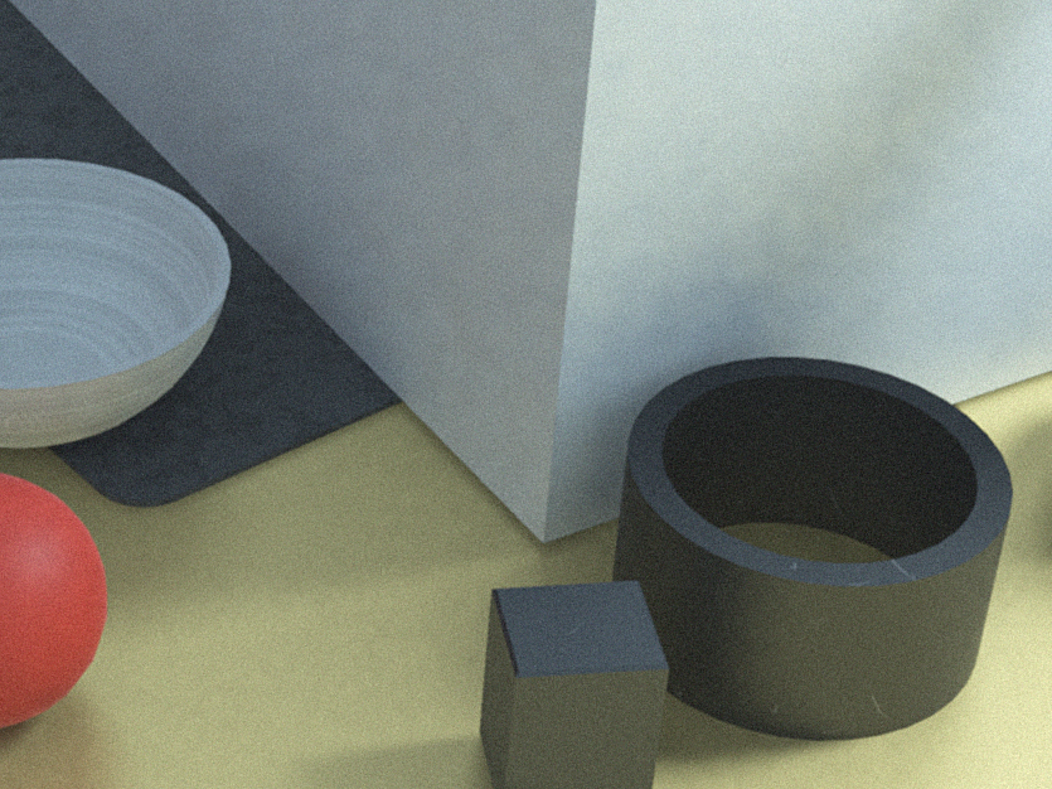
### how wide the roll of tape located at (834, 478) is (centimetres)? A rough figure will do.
9

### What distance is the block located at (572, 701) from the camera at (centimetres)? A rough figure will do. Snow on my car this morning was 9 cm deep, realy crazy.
59

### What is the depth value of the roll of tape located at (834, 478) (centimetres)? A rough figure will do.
70

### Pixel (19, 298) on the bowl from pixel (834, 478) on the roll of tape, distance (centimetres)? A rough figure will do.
24

